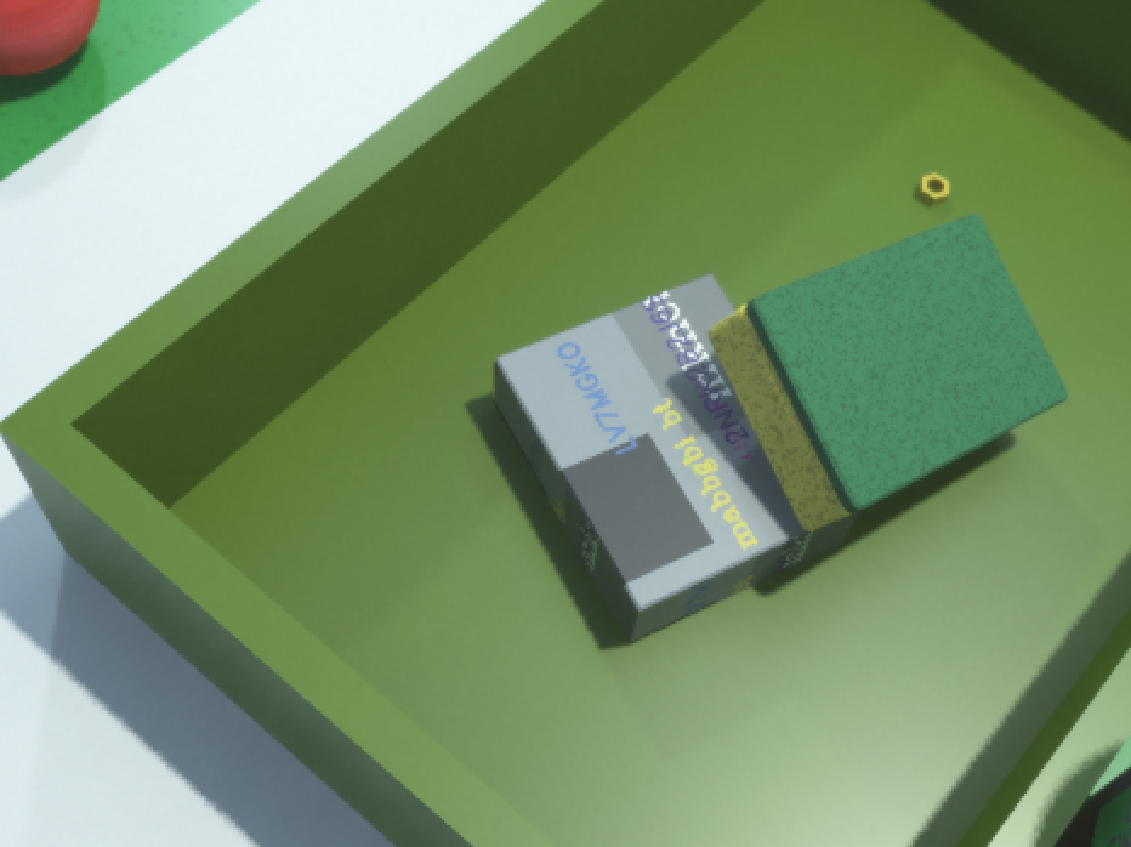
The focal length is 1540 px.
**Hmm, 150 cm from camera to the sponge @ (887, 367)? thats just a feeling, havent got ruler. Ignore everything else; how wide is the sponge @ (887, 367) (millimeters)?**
64 mm.

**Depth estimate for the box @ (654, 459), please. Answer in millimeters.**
447 mm.

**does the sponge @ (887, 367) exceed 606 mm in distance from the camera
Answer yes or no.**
No.

